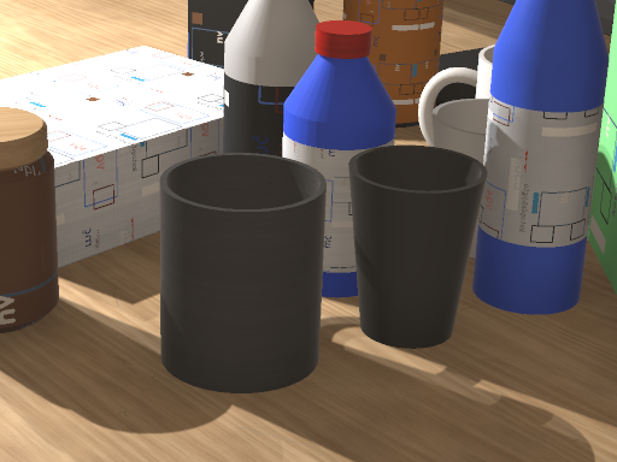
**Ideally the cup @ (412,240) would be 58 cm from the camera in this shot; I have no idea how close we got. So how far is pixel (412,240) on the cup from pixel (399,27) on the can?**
Roughly 35.9 cm.

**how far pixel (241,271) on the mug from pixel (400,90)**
Roughly 41.7 cm.

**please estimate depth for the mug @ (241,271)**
Roughly 64.5 cm.

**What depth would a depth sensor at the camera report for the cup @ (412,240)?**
Roughly 68.7 cm.

